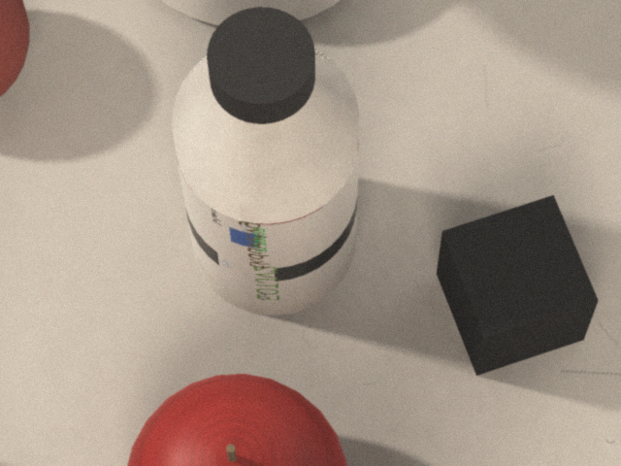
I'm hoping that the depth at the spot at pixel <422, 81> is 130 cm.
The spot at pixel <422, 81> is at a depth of 68.8 cm.
